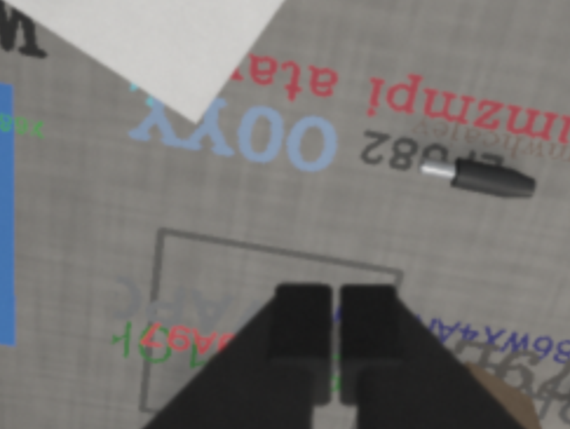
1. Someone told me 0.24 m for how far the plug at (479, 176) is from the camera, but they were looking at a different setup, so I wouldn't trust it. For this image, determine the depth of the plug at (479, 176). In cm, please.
roughly 19.3 cm
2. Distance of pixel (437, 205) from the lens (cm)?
roughly 20.8 cm
